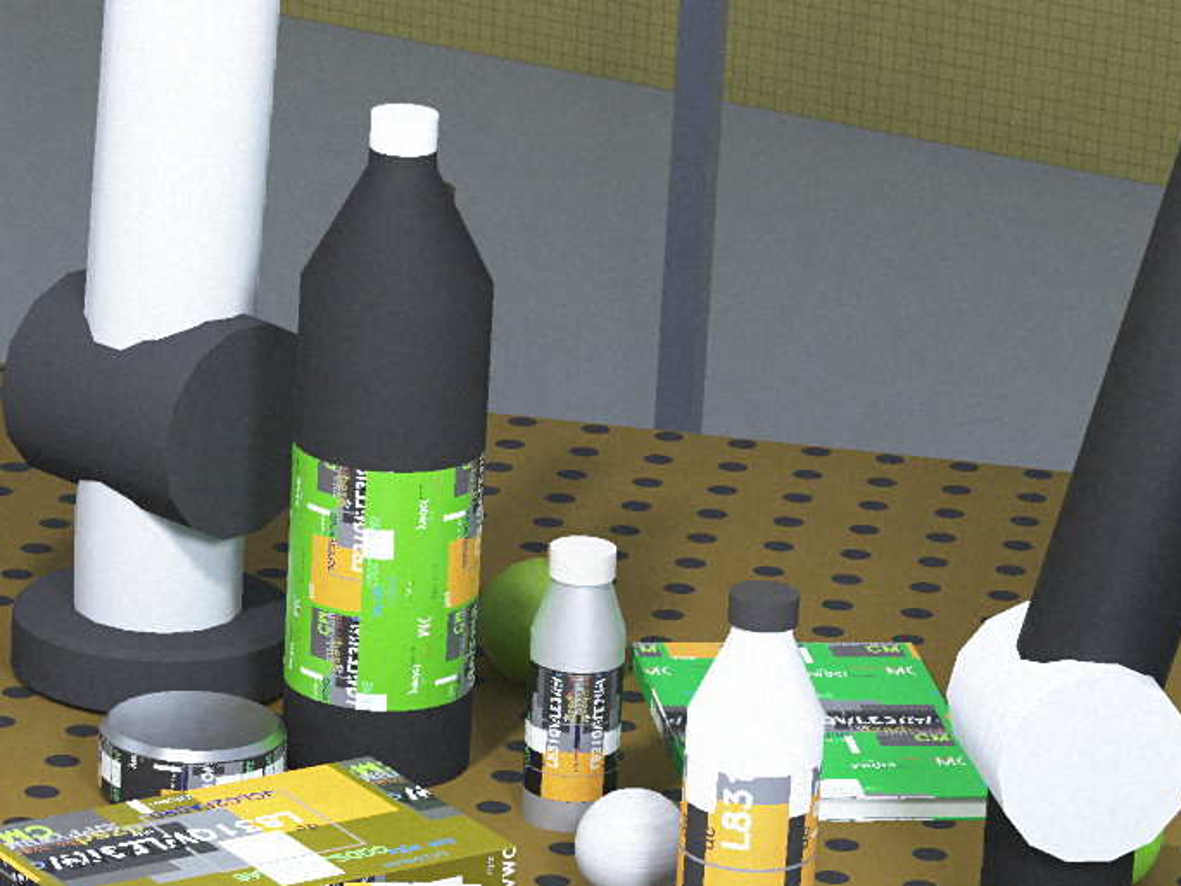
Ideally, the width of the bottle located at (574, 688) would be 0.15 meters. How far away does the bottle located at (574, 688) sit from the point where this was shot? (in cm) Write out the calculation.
True size ≈ 4.2 cm
Opposite edges: (529, 681), (622, 686)
Apparent size = √((622 − 529)² + (686 − 681)²) = 93 px
Focal length ≈ 6280 px
Distance = focal length × true size / apparent size = 6280 × 4.2 / 93 = 283.6 cm
